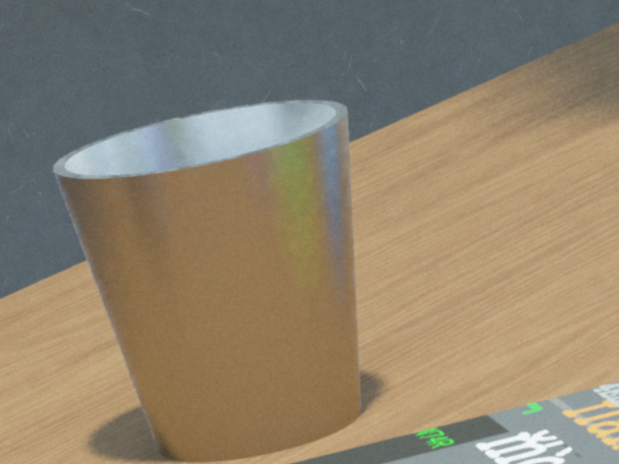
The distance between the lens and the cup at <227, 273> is 100.7 centimeters.
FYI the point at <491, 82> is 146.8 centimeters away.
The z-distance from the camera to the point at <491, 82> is 146.8 centimeters.
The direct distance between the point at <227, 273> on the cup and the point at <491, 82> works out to 47.2 centimeters.
